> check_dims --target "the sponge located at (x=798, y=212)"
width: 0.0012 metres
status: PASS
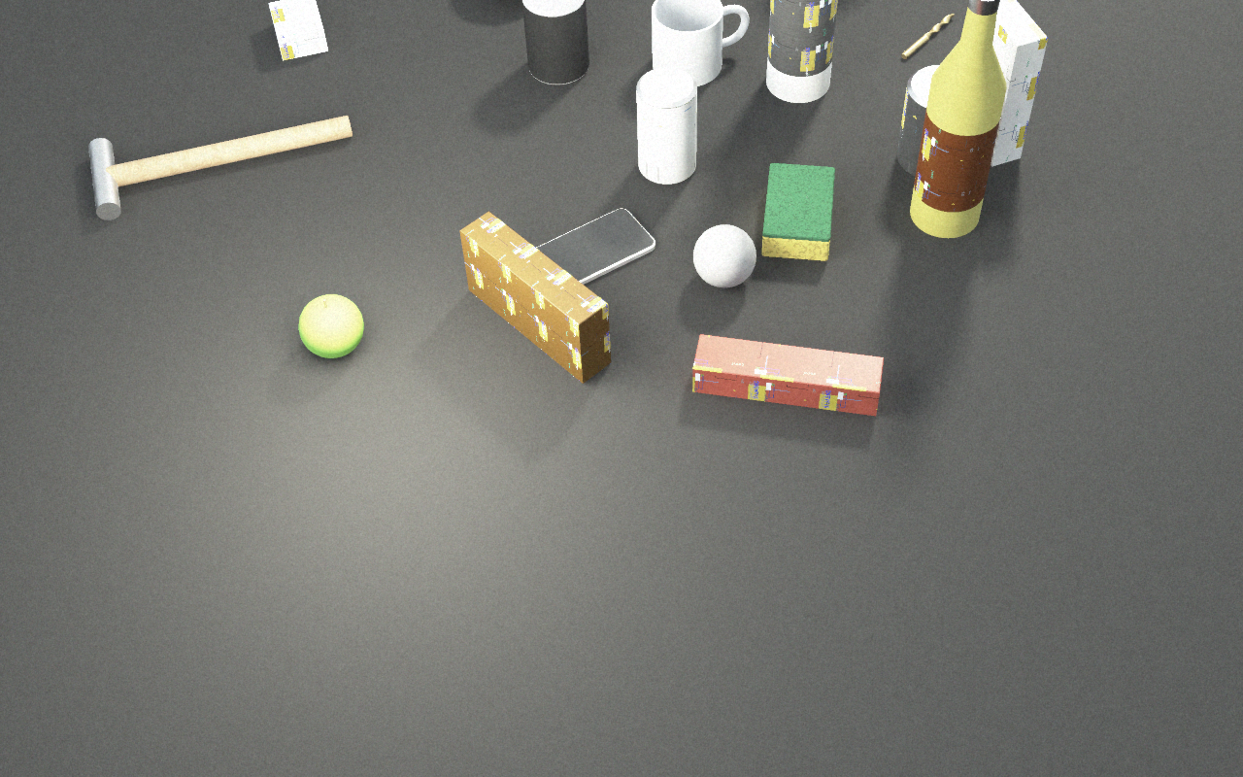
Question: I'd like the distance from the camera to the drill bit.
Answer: Around 1.93 metres.

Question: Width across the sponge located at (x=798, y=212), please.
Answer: About 0.07 metres, going by the photo. Is 0.0012 metres a typo?

